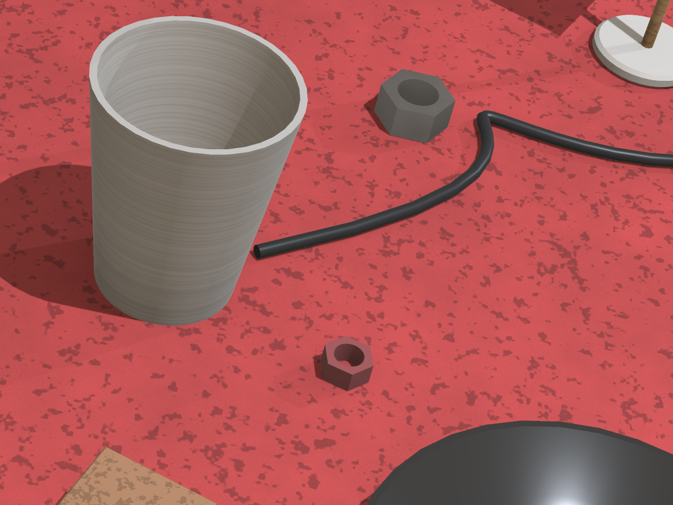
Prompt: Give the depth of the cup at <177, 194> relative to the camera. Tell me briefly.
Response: About 28.3 in from the camera.

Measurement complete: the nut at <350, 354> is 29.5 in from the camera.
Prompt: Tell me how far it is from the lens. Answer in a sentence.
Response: It's 29.5 in.

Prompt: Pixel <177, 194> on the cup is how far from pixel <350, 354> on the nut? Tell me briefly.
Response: Straight line: 4.3 in.

